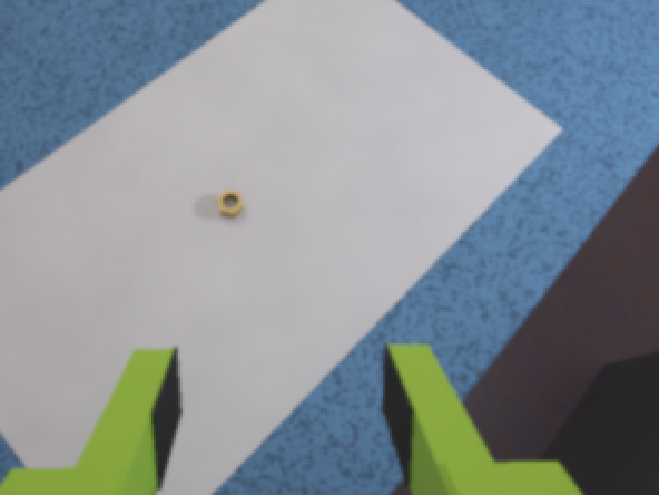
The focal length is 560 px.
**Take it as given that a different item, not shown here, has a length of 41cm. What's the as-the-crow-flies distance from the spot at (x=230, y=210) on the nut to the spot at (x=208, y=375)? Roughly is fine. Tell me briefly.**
Around 10cm.

